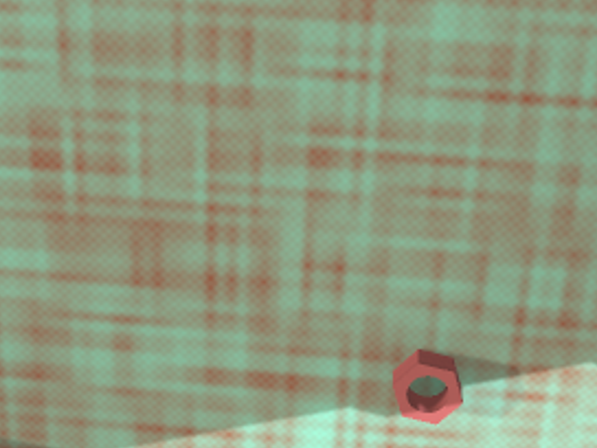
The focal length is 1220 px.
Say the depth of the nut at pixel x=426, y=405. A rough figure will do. 0.19 m
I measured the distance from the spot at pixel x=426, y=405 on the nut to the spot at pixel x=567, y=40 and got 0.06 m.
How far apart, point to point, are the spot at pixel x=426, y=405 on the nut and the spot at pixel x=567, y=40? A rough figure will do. 0.06 m
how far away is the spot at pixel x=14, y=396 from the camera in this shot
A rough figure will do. 0.2 m
